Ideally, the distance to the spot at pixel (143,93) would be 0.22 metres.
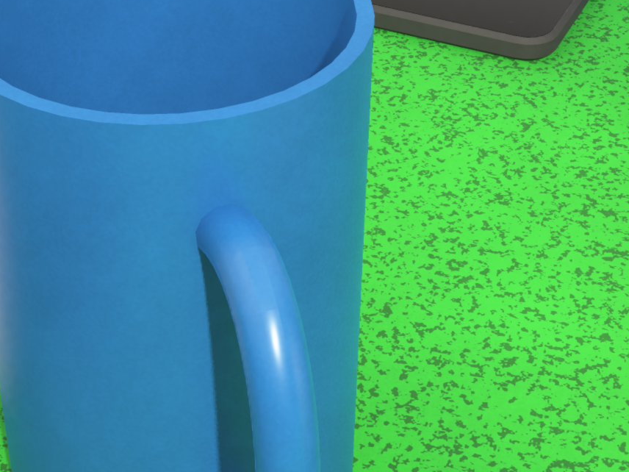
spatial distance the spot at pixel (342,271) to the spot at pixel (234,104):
0.053 metres.
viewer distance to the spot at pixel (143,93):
0.294 metres.
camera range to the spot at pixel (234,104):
0.295 metres.
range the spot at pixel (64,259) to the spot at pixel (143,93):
0.066 metres.
